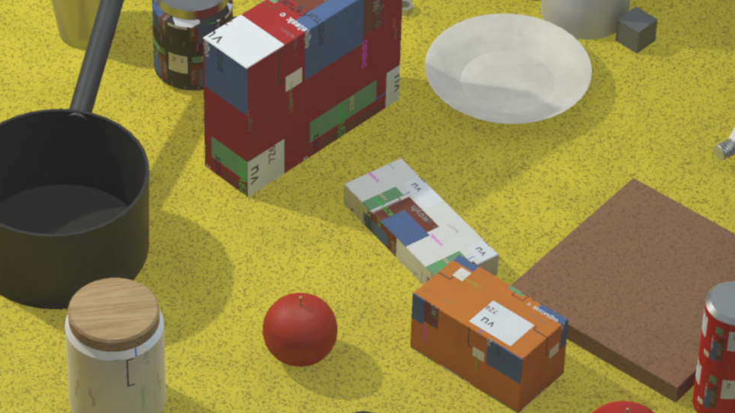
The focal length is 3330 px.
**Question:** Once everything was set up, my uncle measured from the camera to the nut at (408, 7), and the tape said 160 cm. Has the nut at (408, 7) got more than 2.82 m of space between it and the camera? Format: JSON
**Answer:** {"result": false}

